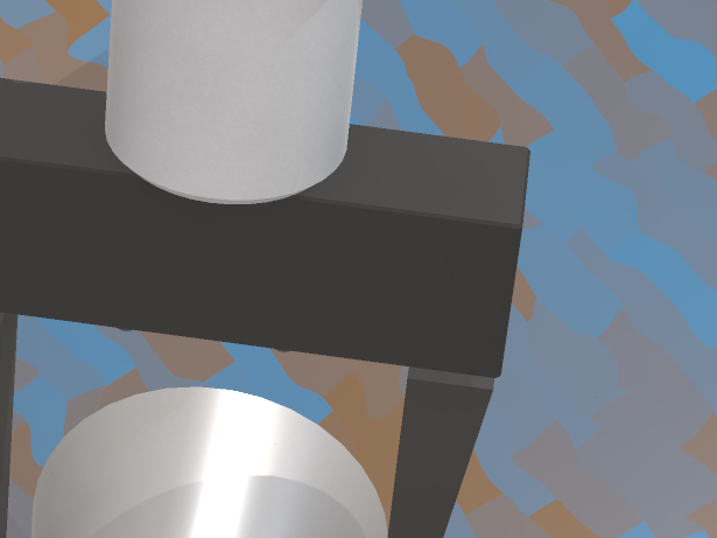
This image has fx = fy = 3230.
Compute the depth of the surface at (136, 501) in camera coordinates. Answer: 744 mm
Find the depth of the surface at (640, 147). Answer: 2020 mm
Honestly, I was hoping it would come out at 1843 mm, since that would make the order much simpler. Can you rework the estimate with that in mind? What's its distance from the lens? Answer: 2020 mm
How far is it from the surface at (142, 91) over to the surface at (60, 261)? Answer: 49 mm
